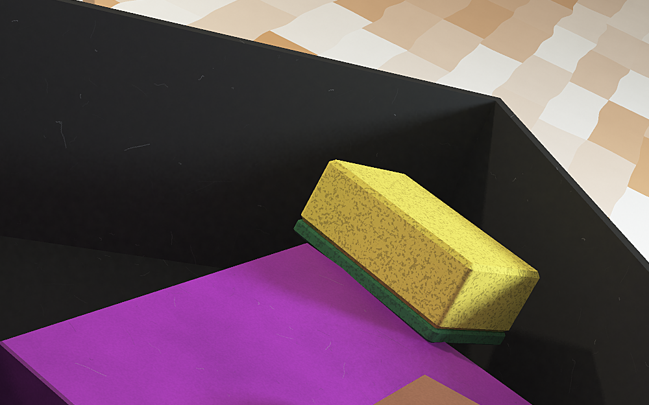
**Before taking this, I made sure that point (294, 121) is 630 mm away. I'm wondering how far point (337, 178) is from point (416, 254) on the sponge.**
A straight line from point (416, 254) on the sponge to point (337, 178) would be 53 mm long.

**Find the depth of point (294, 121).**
Point (294, 121) is at a depth of 630 mm.

